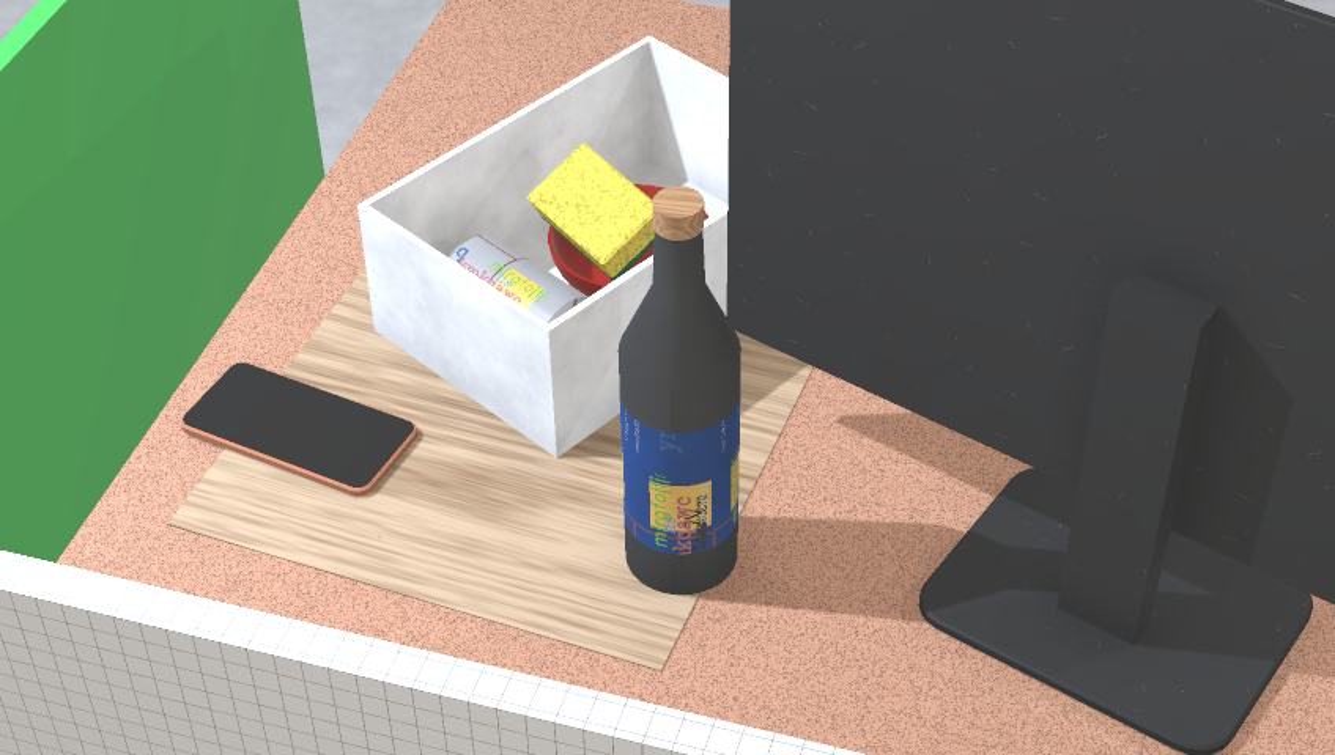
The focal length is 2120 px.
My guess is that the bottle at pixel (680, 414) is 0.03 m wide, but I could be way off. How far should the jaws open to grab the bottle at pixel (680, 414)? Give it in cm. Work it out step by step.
Depth ≈ 130.8 cm
Endpoints: (621, 390), (739, 390)
Size in the image = 739 − 621 = 118 px
Physical size = depth × size in the image / focal length = 130.8 × 118 / 2120 = 7.3 cm
